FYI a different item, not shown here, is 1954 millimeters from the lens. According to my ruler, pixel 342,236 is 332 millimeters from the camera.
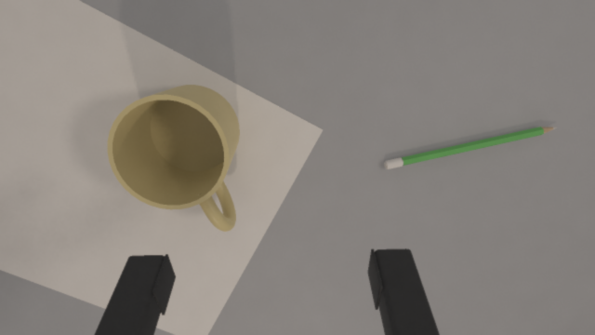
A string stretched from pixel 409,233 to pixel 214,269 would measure 183 millimeters.
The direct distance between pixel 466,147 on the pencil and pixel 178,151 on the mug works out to 240 millimeters.
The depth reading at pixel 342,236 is 332 millimeters.
